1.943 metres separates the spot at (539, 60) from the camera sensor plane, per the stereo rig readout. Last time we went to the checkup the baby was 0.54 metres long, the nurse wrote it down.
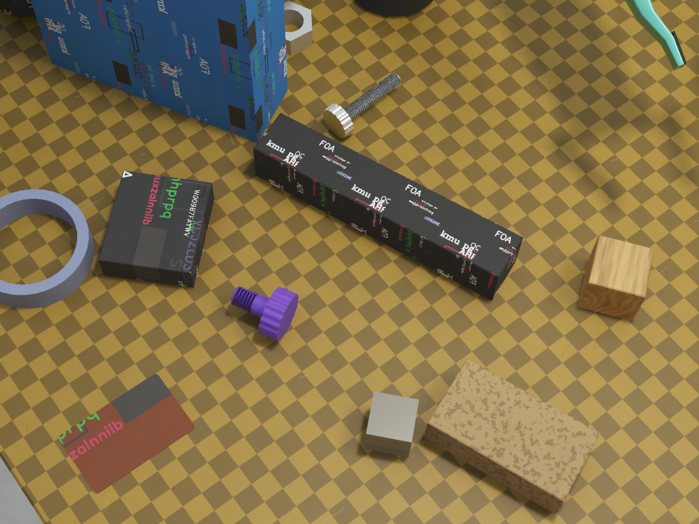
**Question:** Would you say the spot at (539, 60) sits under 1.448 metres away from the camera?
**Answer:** no

